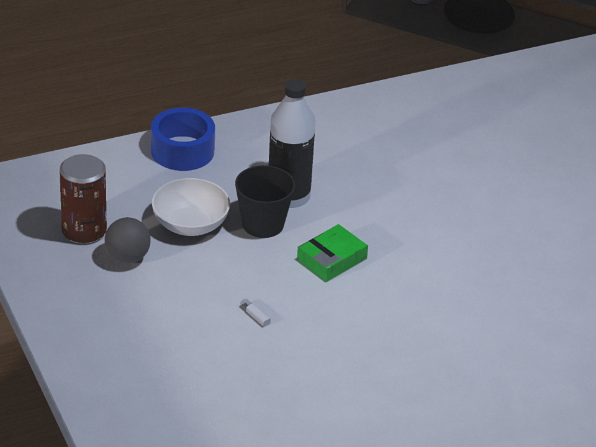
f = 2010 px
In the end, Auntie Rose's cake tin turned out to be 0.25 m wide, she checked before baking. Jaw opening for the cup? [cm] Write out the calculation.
Depth: about 295.1 cm
Opposite edges: (236, 193), (288, 208)
Size in the image = sqrt((288 - 236)^2 + (208 - 193)^2) = 54 px
Real size = depth * size in the image / focal length = 295.1 * 54 / 2010 = 7.9 cm
